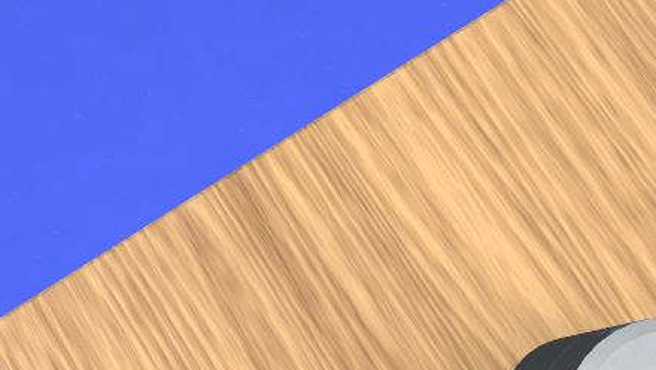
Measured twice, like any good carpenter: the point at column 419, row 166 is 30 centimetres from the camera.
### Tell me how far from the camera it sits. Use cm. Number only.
30

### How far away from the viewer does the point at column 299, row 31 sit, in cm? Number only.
93

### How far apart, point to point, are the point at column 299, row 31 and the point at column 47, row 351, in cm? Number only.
68.1

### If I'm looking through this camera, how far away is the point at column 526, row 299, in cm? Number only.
28.8

